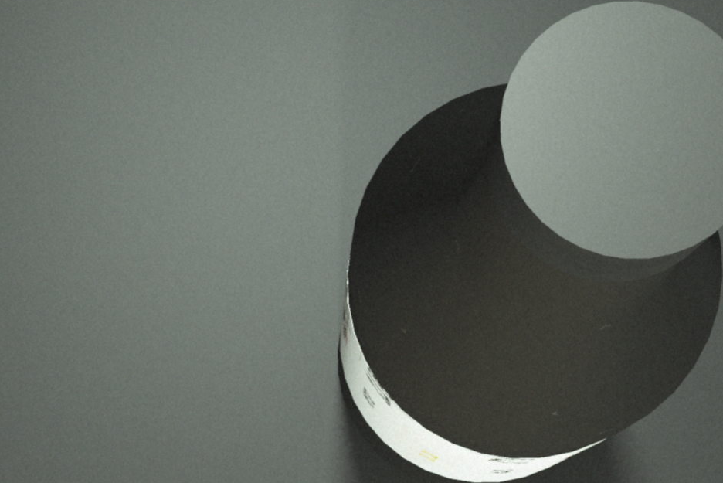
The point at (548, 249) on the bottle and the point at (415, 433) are 5 inches apart.
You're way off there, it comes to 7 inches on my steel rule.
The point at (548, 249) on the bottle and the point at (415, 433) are 7 inches apart.
